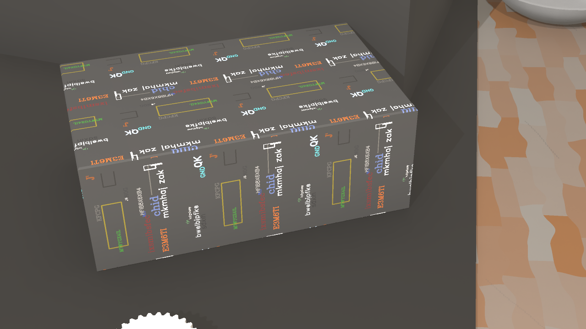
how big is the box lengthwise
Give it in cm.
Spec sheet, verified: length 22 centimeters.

22 centimeters

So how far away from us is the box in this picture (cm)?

About 53 centimeters

